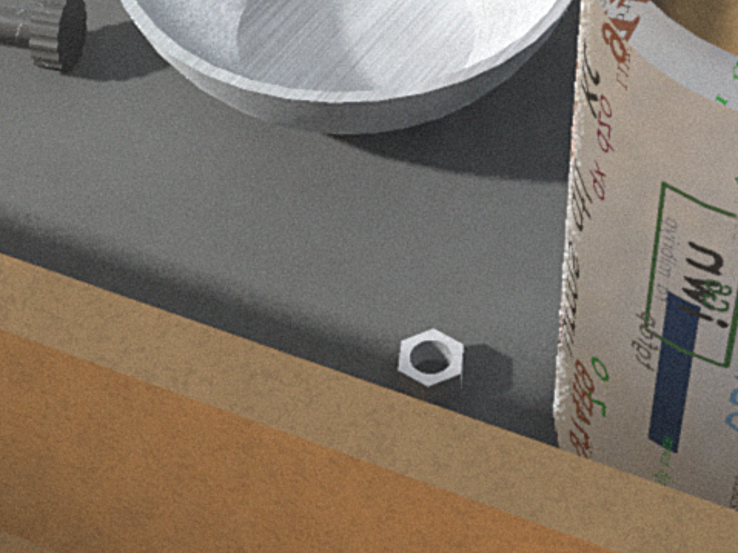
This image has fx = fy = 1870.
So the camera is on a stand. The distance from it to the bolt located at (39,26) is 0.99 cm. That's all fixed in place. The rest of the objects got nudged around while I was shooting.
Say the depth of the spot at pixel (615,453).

34.1 cm

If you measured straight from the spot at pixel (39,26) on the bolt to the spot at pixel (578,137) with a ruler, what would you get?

17.7 cm

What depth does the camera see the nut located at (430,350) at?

39 cm

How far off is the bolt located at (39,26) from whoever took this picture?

That 0.99 cm doesn't fit this picture. I'd estimate 43.8 cm.

